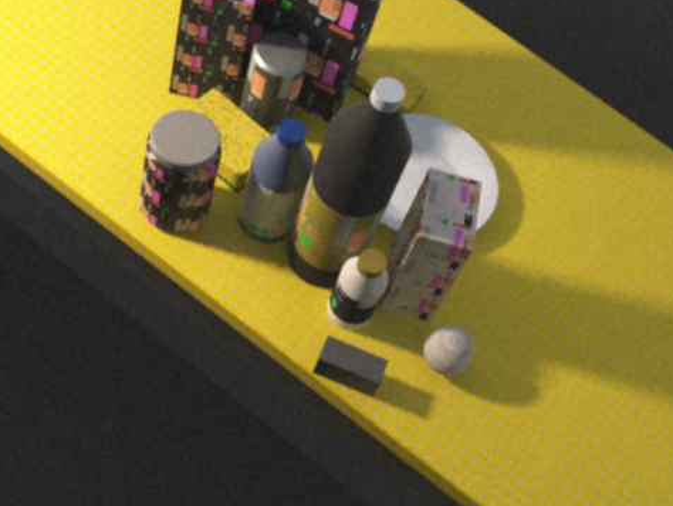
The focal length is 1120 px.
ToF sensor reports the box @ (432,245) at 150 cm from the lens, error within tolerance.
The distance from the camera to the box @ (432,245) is 150 cm.
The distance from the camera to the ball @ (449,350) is 157.6 cm.
